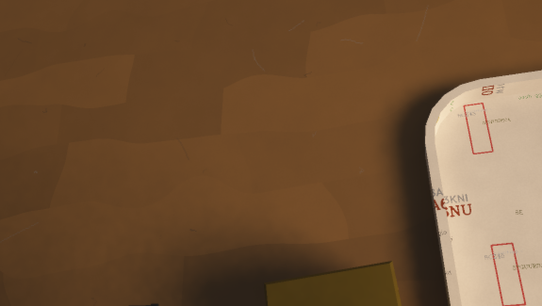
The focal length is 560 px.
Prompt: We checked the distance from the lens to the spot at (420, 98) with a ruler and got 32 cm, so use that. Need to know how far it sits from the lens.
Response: 32 cm.

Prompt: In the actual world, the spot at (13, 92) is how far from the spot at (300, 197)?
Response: 22.3 cm.

